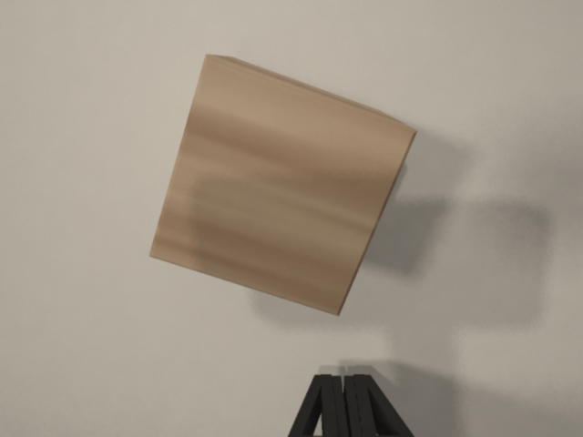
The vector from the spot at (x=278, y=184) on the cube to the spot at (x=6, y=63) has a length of 7 cm.
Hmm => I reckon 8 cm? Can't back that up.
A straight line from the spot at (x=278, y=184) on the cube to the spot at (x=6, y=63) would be 7 cm long.
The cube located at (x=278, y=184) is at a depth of 8 cm.
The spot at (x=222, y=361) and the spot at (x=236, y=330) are 1 cm apart.
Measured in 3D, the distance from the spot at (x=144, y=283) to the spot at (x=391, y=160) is 7 cm.
